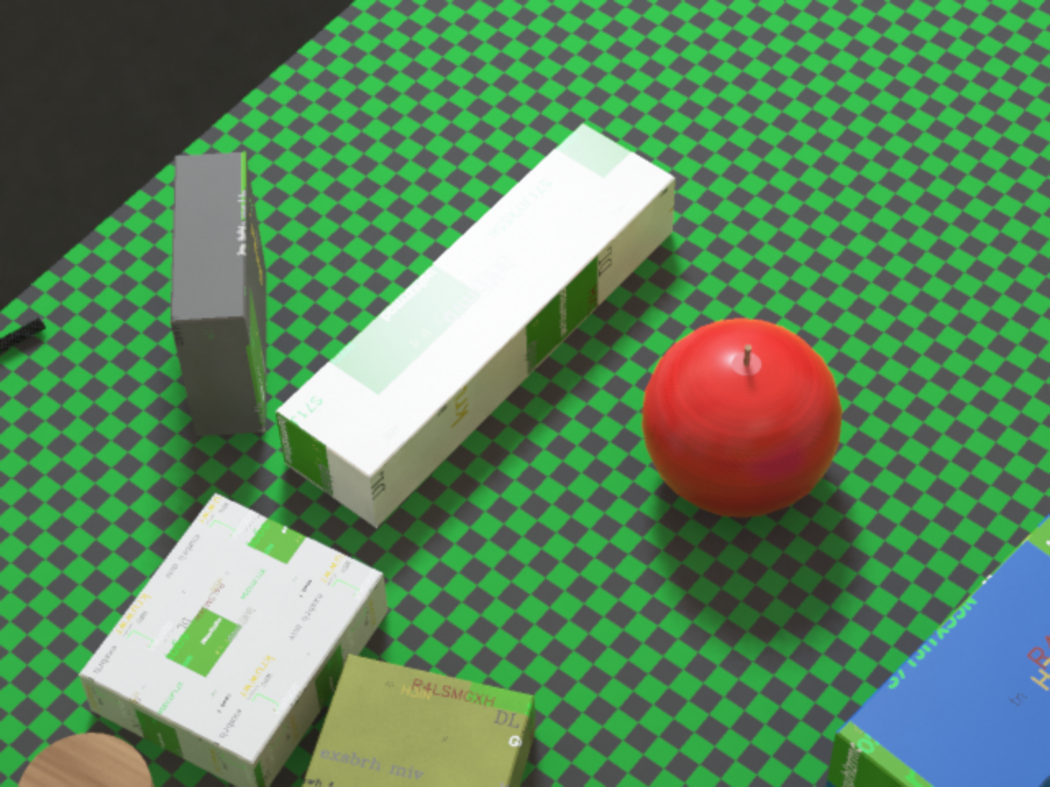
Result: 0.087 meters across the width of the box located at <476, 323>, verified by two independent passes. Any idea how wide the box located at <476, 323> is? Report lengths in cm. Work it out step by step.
Physical span = 8.7 cm, as given
Answer: 8.7 cm
